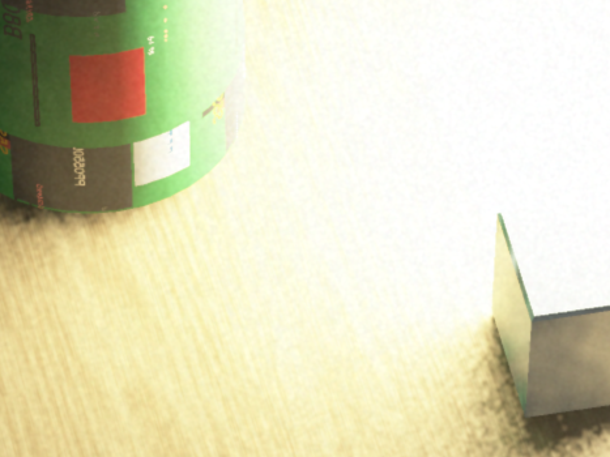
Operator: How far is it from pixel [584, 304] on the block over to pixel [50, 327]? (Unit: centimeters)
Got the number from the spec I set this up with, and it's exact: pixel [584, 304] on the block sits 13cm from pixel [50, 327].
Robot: 13cm
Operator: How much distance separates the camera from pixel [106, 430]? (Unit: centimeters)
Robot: 101cm
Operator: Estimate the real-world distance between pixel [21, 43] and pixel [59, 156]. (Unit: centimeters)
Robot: 3.6cm
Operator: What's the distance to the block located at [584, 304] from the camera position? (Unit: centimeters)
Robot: 99.1cm
